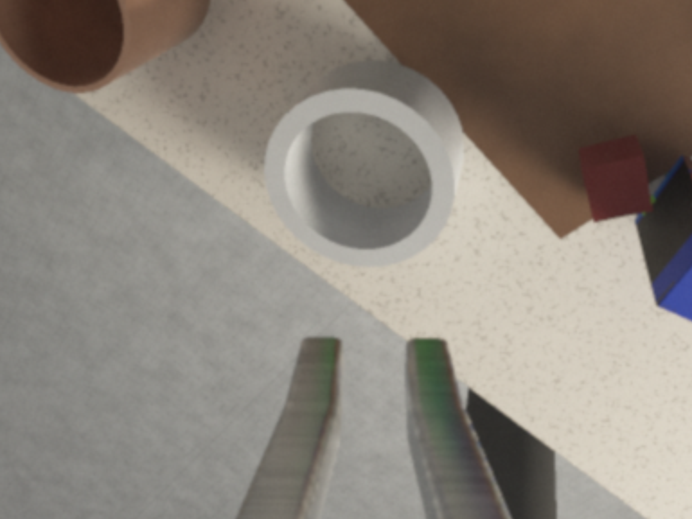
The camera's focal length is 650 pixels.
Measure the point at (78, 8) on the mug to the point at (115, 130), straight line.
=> 114.1 cm
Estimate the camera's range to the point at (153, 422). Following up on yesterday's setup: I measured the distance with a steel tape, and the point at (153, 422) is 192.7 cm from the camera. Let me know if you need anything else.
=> 192.7 cm
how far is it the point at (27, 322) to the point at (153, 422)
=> 45.4 cm
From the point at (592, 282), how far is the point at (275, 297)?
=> 122 cm
